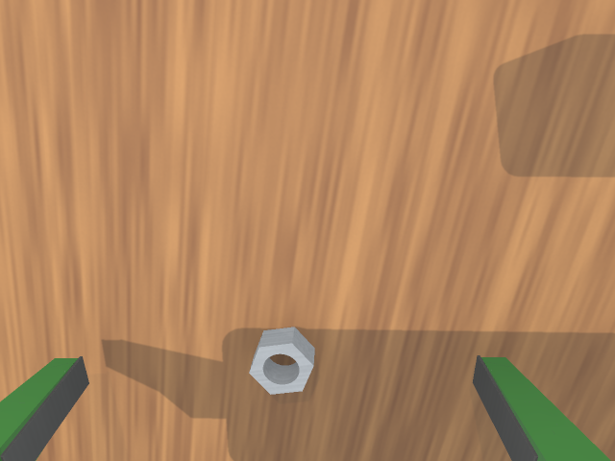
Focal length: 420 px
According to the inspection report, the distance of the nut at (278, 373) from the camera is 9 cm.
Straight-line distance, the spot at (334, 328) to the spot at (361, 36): 6 cm.
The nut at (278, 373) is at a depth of 9 cm.
